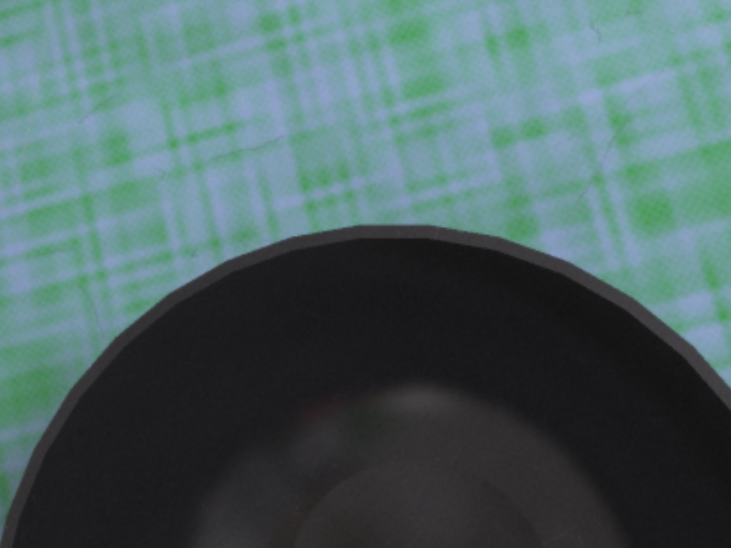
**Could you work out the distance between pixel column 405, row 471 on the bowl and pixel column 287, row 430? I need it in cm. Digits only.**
3.4

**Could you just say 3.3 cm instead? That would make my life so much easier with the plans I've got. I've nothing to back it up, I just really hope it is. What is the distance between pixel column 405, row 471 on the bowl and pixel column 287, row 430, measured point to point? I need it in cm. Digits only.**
3.4

